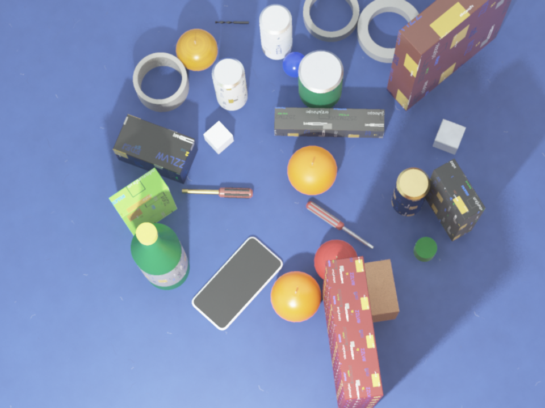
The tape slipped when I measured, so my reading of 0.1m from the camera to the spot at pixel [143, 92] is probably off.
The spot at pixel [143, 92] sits 2.26m from the camera.
